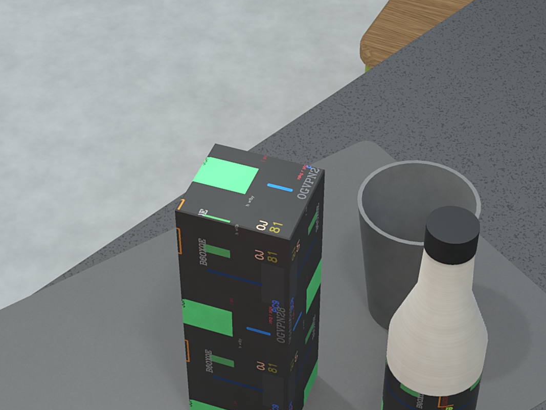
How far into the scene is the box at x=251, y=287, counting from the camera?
0.781 meters
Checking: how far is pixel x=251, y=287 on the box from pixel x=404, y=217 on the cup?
0.211 meters
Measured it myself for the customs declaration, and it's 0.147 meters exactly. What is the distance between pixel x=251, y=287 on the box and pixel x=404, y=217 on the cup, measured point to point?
0.147 meters
